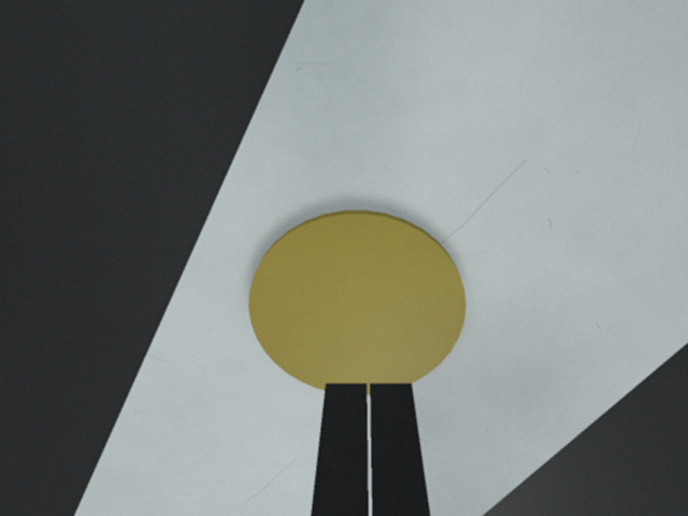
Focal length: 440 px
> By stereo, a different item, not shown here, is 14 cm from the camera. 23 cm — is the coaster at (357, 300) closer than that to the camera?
yes
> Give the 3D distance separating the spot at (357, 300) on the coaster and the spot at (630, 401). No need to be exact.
roughly 14 cm
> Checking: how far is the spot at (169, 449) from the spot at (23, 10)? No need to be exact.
Estimated: 21 cm.
